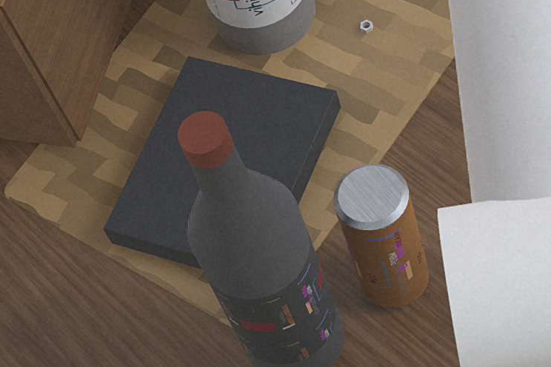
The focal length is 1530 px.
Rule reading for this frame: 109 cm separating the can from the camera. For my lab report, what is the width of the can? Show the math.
Distance ~ 109.0 cm, as given
Endpoints: (346, 244), (417, 227)
Apparent size = sqrt((417 - 346)**2 + (244 - 227)**2) = 73 px
Actual size = distance * apparent size / focal length = 109.0 * 73 / 1530 = 5.2 cm
